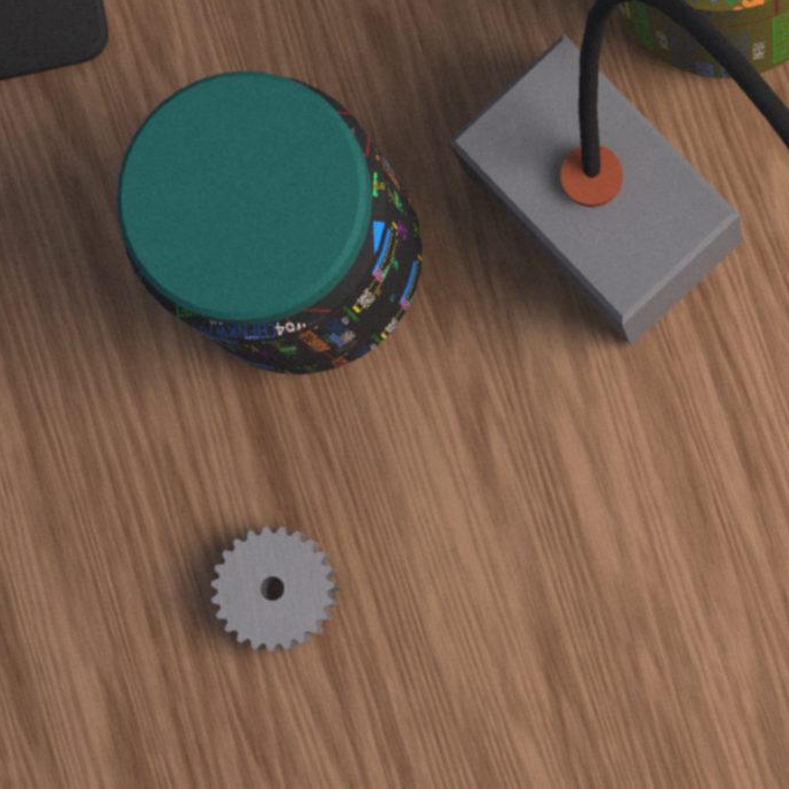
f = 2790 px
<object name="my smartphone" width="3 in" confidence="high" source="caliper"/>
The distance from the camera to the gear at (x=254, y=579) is 37 in.
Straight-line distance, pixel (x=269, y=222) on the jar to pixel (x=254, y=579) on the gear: 6 in.
